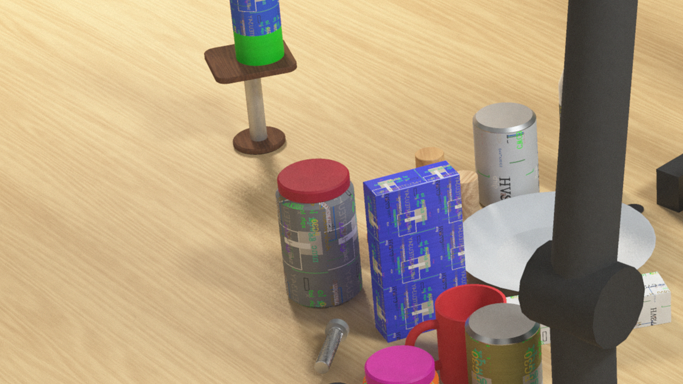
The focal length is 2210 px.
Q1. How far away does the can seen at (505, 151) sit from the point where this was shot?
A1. 2.54 metres

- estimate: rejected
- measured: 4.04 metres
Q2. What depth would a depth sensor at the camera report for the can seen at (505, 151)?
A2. 4.04 metres

